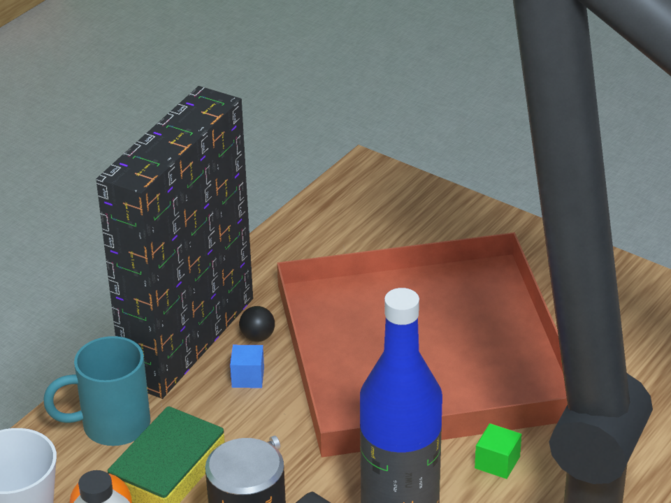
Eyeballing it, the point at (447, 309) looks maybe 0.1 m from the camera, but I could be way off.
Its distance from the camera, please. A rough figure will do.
2 m.
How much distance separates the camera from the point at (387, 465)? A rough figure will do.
1.6 m.
